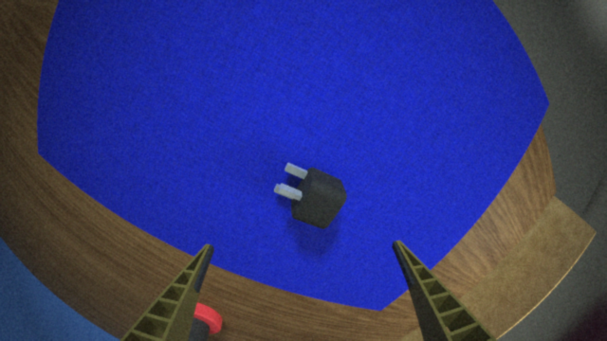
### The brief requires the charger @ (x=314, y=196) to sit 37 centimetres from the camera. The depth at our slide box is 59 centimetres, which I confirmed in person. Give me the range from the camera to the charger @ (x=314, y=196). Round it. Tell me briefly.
The charger @ (x=314, y=196) sits about 17 centimetres away.

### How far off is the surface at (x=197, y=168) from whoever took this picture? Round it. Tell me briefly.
Looks like 19 centimetres.

